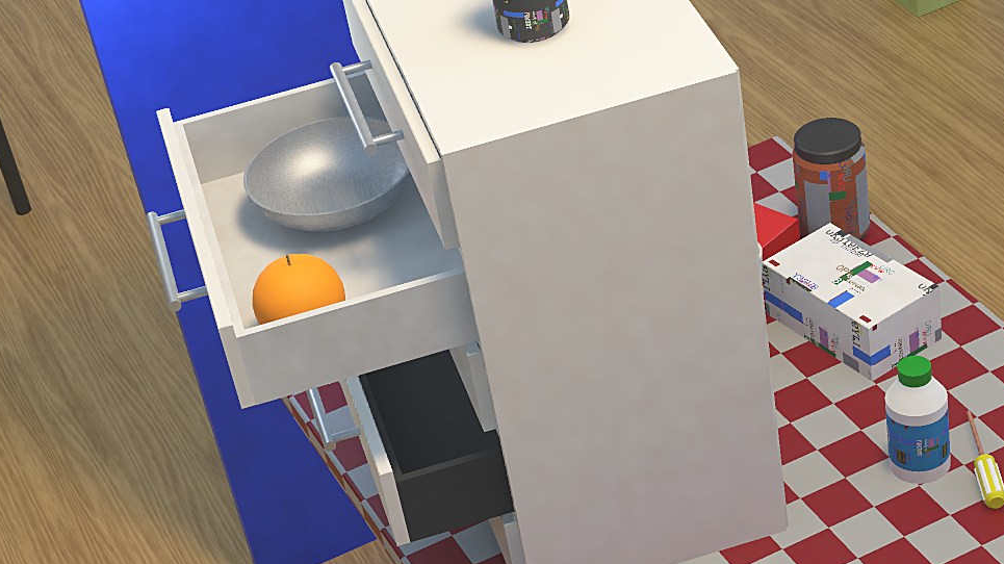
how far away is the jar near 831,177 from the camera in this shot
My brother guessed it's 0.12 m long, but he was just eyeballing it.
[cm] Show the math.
True size ≈ 11.0 cm
Edge pixels: (826, 117), (833, 223)
Size in pixels = √((833 - 826)² + (223 - 117)²) = 106 px
Focal length ≈ 2270 px
Distance from the camera = focal length · true size / size in pixels = 2270 · 11.0 / 106 = 235.6 cm
